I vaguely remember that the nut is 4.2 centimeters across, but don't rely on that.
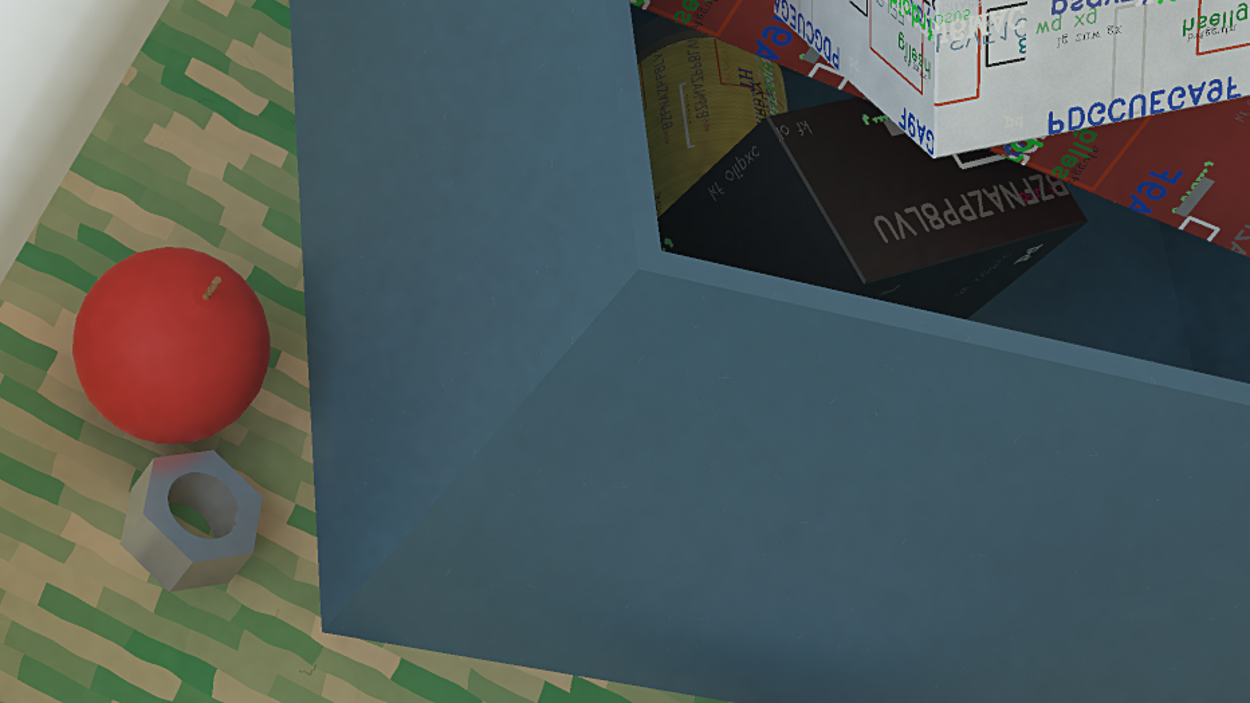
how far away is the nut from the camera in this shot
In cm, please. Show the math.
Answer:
Real size ≈ 4.3 cm
Edges: (142, 474), (240, 568)
Size in the image = sqrt((240 - 142)^2 + (568 - 474)^2) = 136 px
Focal length ≈ 3330 px
Depth = focal length * real size / size in the image = 3330 * 4.3 / 136 = 105.3 cm
